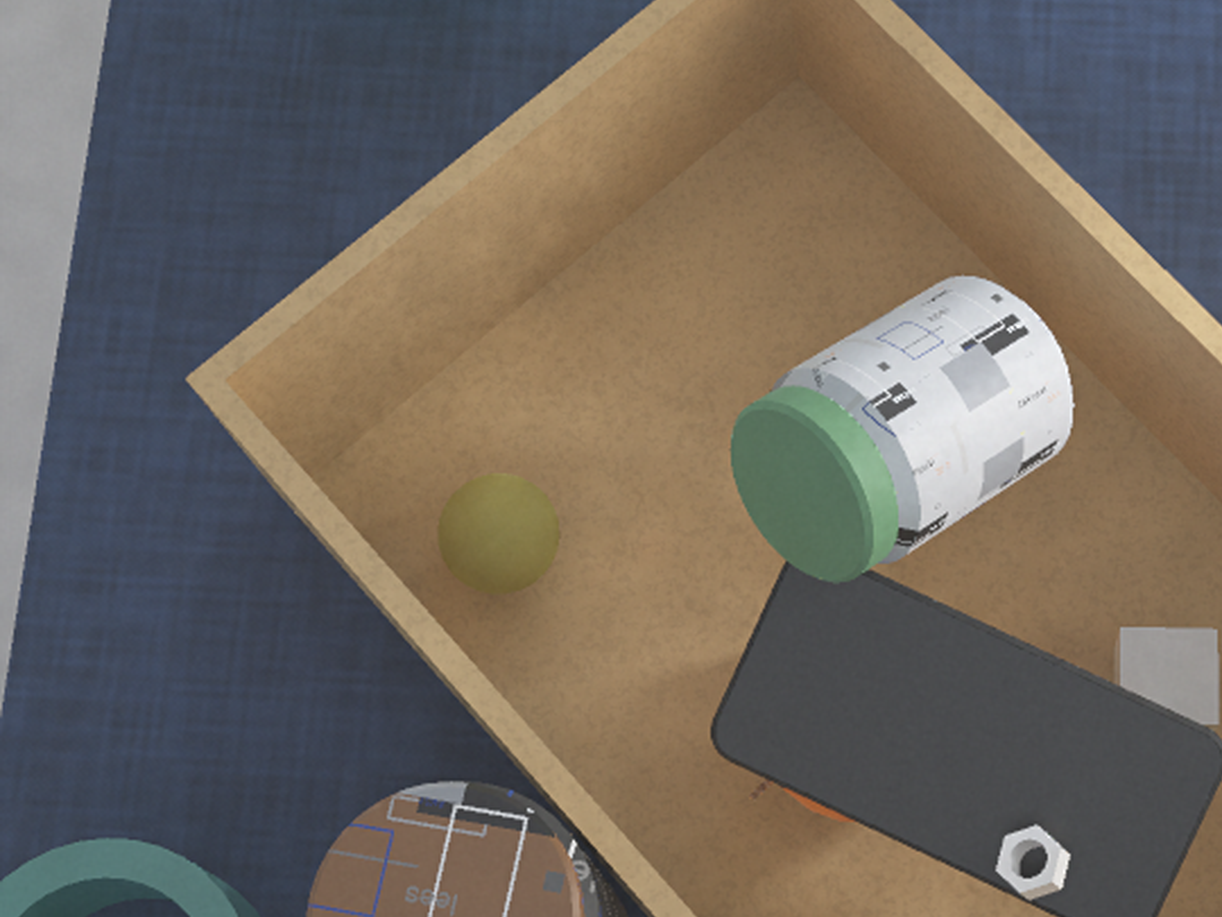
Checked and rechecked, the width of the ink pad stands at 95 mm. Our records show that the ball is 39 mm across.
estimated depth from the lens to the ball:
875 mm.
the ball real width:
39 mm.
